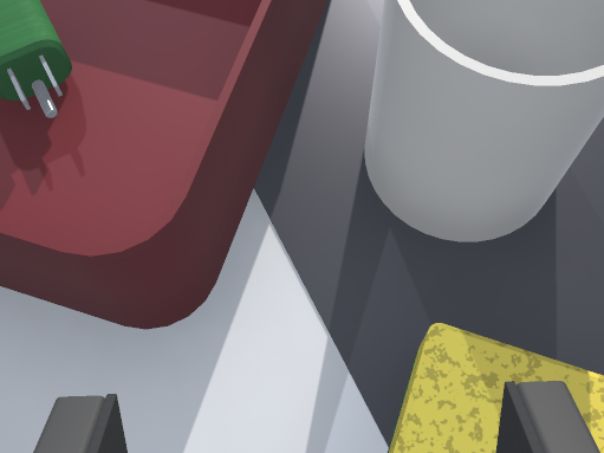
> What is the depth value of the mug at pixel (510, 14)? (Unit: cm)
25.9 cm
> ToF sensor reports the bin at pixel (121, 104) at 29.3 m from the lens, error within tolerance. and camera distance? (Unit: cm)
I think there's been a mix-up: it looks like 29.3 cm, not 29.3 m.
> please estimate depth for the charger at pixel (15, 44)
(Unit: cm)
27.3 cm
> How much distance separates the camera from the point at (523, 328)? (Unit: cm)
25.7 cm
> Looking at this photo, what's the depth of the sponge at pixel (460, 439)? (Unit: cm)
21.1 cm
